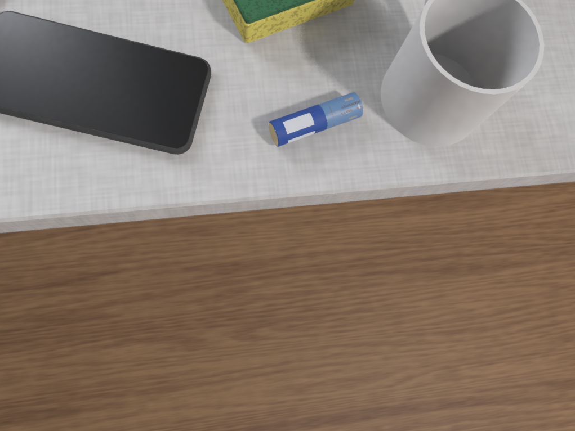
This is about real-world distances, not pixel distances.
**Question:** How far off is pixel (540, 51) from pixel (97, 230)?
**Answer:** roughly 1119 mm

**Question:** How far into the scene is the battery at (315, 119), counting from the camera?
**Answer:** roughly 342 mm

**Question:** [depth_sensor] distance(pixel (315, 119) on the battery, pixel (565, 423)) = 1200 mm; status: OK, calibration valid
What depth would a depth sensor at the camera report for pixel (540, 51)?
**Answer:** roughly 290 mm

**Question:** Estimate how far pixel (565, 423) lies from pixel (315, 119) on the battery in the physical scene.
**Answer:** 1200 mm

